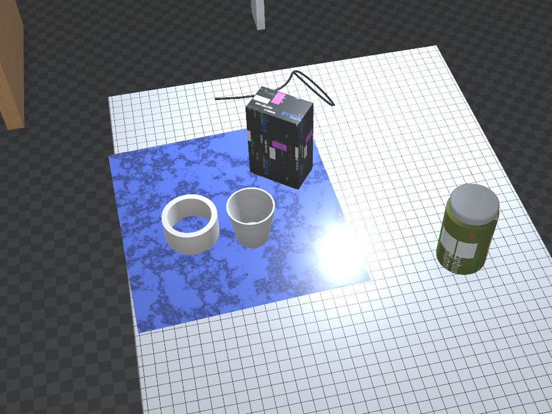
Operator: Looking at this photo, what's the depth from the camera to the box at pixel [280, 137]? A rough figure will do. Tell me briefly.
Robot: Close to 137 cm.
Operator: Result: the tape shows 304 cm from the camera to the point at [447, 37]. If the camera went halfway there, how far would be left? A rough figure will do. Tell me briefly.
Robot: That would be 152 cm.
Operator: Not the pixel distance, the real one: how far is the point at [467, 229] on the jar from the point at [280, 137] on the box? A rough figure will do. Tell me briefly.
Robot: 34 cm
